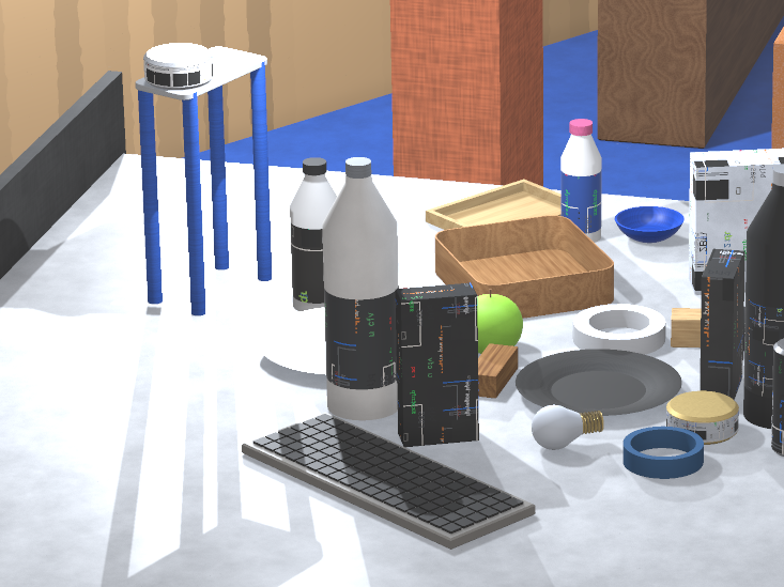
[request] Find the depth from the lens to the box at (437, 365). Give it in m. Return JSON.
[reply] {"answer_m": 4.65}
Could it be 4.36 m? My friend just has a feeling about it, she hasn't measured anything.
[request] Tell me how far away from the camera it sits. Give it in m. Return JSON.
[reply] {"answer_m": 4.65}
